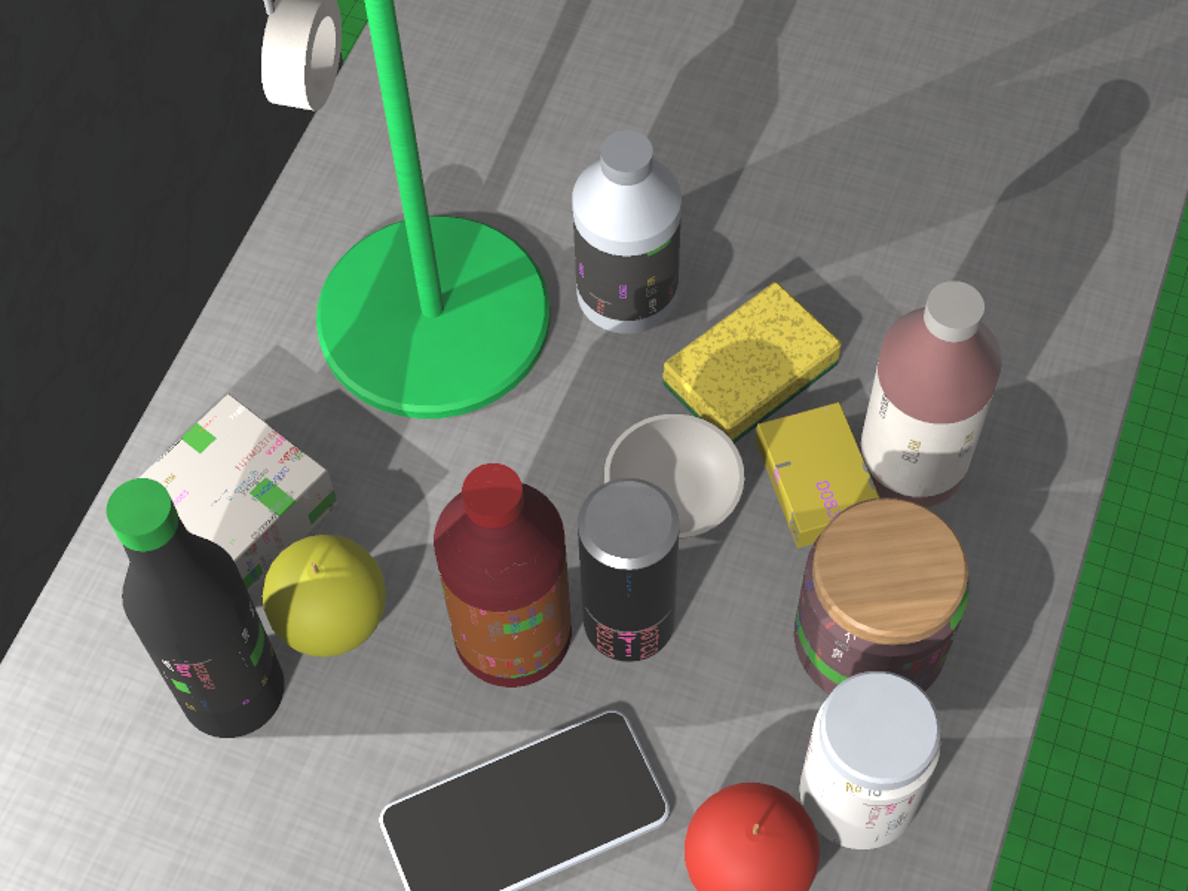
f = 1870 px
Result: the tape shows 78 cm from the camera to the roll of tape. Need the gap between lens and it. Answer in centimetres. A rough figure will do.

78 cm

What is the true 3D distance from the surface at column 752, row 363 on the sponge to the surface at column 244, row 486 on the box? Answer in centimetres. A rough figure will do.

about 31 cm

